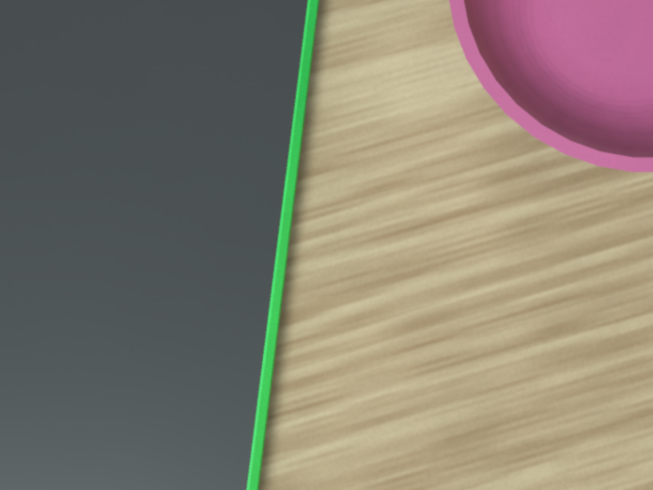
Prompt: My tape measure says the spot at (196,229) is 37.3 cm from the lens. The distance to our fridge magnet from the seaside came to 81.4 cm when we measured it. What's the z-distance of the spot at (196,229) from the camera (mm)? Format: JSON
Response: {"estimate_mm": 373}

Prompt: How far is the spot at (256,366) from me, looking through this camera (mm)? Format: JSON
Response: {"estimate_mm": 368}

